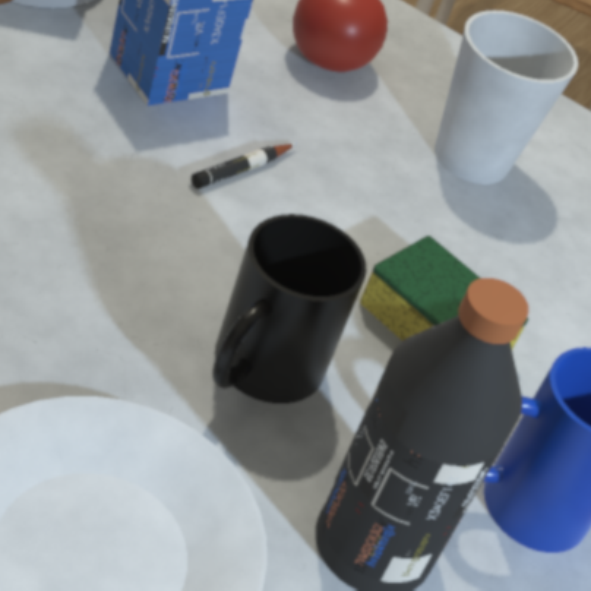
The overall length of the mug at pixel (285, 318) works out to 11 cm.
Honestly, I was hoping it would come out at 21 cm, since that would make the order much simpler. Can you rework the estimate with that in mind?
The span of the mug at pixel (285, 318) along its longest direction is 11 cm.
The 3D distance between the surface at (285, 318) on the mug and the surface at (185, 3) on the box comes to 28 cm.
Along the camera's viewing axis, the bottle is 62 cm out.
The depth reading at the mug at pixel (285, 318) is 73 cm.
